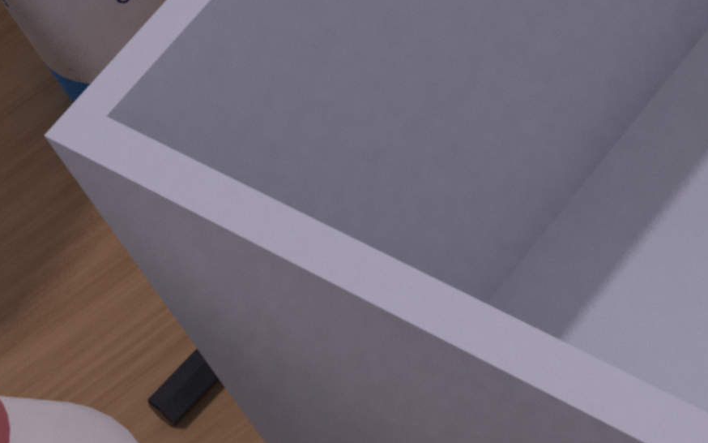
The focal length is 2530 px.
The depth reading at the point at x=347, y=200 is 48 cm.
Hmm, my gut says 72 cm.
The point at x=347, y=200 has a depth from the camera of 48 cm.
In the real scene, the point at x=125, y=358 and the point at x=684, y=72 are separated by 14 cm, point to point.
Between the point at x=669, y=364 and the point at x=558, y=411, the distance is 14 cm.
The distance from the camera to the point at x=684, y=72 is 55 cm.
